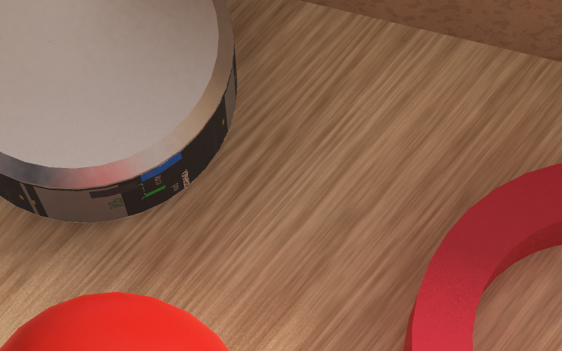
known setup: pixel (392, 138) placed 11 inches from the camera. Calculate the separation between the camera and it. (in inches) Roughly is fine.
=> 11
